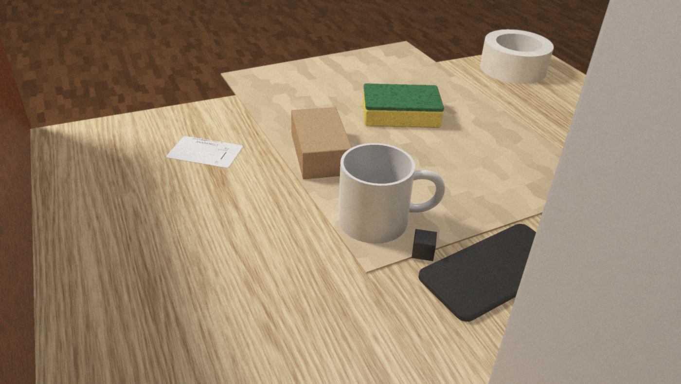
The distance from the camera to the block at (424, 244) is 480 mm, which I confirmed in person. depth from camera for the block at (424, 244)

No need to estimate: it's 480 mm.

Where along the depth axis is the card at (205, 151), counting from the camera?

613 mm.

